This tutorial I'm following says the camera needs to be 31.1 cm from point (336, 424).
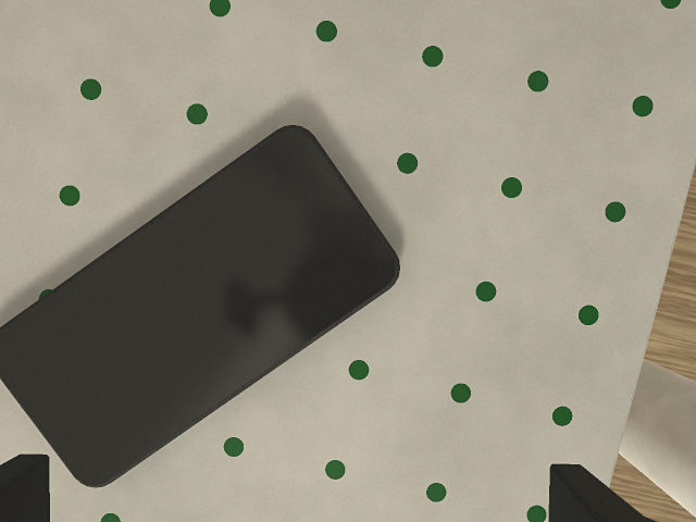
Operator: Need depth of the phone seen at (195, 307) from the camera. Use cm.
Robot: 22 cm.
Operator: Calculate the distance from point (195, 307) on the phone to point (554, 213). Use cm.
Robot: 14.9 cm.
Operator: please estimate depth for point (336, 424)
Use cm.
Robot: 23.1 cm.
